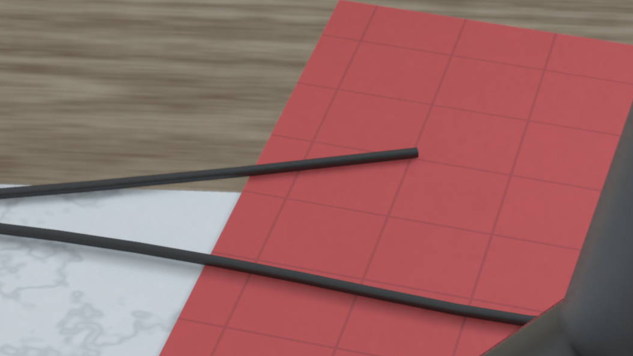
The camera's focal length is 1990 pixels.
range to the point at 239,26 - 0.97 m.
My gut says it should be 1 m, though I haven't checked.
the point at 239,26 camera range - 0.97 m.
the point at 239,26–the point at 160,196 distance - 0.4 m.
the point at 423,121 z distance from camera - 0.612 m.
